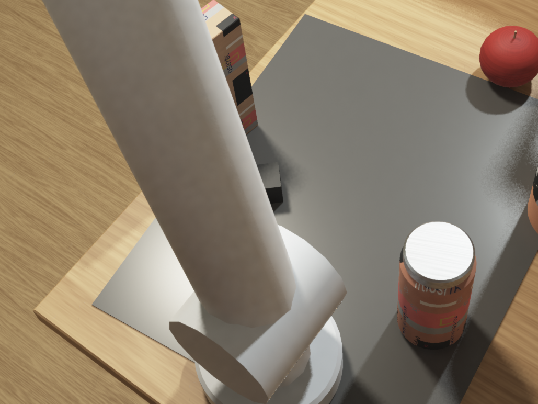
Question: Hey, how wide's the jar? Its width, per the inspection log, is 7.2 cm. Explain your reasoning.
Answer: Real span ~ 7.2 cm (given)
No estimate is needed, so the answer is 7.2 cm.
